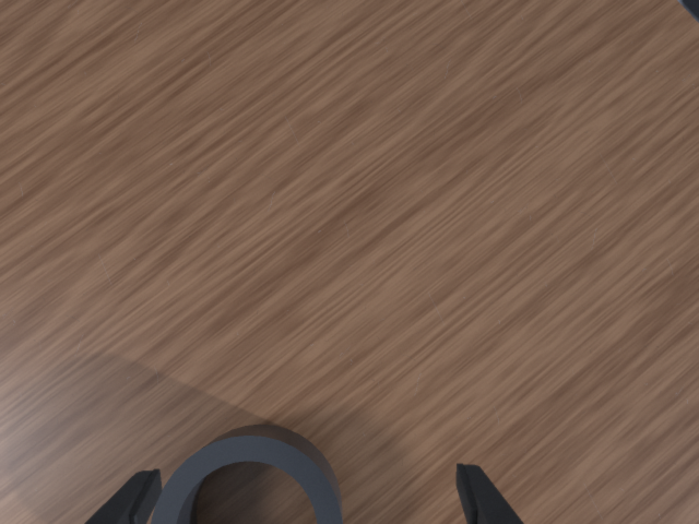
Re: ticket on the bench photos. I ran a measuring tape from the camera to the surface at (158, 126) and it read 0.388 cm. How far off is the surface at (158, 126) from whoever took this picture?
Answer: That 0.388 cm doesn't fit this picture. I'd estimate 0.388m.
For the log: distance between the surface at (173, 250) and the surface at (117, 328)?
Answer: 0.061m.
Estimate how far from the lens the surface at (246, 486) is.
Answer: 0.353m.
